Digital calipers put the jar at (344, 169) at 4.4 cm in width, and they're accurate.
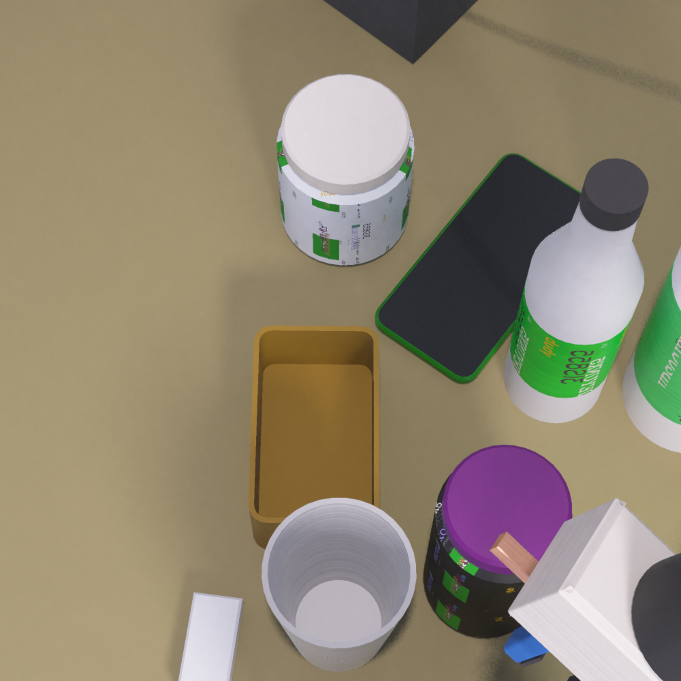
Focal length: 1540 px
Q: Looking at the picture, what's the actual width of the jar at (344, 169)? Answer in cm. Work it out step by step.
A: Physical size = 4.4 cm (given)
Answer: 4.4 cm
